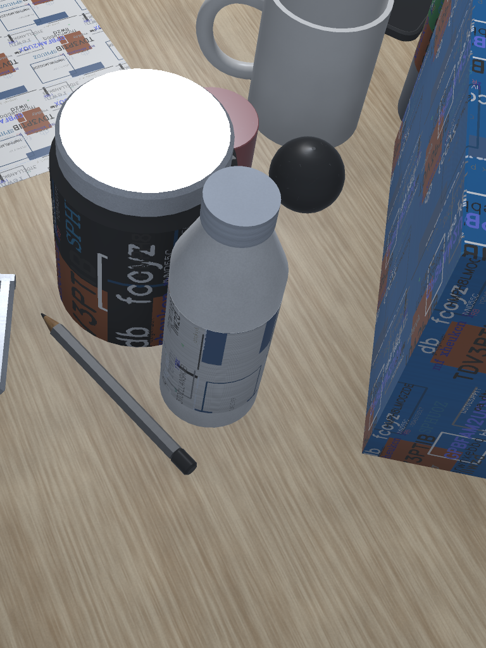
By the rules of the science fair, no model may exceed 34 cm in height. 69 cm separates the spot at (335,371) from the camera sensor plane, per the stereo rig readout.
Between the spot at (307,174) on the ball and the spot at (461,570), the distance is 30 cm.
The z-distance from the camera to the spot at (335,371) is 69 cm.
